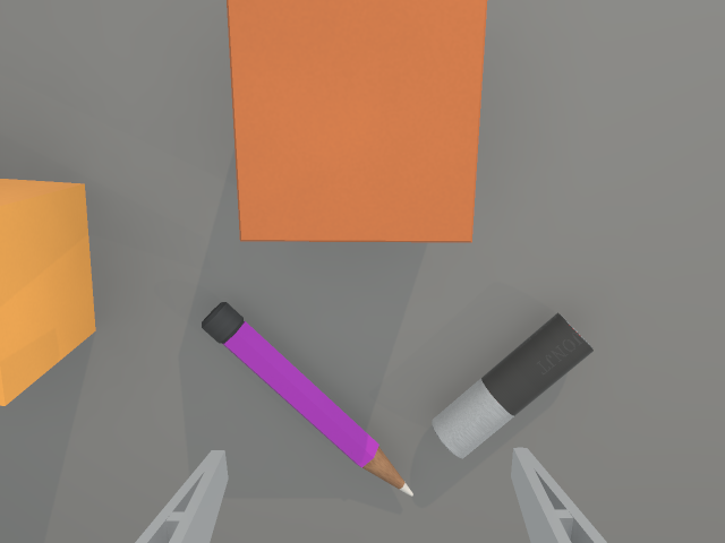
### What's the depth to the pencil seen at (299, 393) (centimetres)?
Roughly 16.1 centimetres from the viewpoint.

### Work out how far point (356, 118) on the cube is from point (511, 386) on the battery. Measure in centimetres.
I'd say 9.1 centimetres.

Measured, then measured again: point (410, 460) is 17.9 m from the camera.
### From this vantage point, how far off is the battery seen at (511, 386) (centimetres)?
Maybe 15.6 centimetres.

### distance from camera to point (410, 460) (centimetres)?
That 17.9 m doesn't fit this picture. I'd estimate 17.9 centimetres.

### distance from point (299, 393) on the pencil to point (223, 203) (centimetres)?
Just about 5.9 centimetres.

